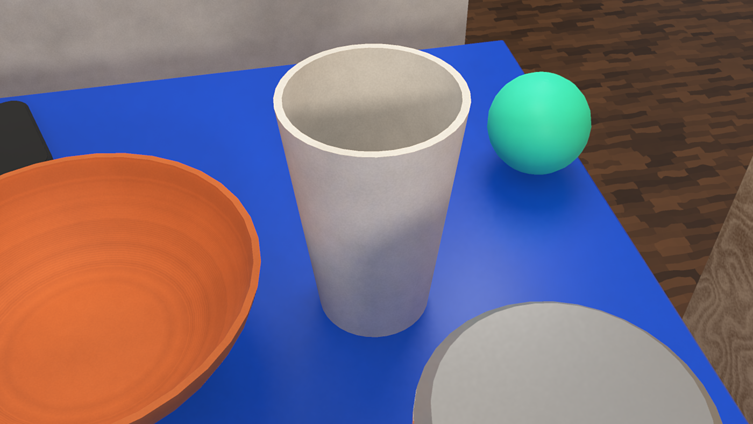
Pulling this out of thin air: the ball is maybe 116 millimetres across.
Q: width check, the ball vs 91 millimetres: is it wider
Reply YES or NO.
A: NO.
